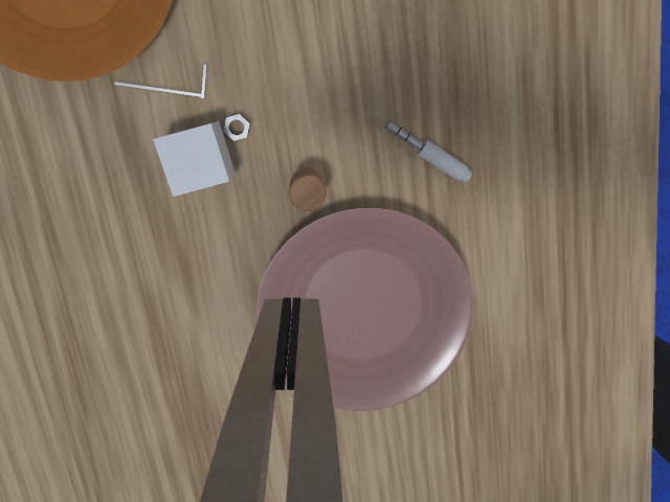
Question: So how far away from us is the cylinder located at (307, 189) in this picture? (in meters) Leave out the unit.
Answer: 0.365

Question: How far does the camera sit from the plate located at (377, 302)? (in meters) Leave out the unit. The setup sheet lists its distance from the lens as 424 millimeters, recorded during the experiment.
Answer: 0.424

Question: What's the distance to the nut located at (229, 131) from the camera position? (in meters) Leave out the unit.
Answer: 0.379

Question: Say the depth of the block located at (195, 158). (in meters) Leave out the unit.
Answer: 0.354

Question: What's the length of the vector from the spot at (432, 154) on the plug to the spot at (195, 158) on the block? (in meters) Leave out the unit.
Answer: 0.161

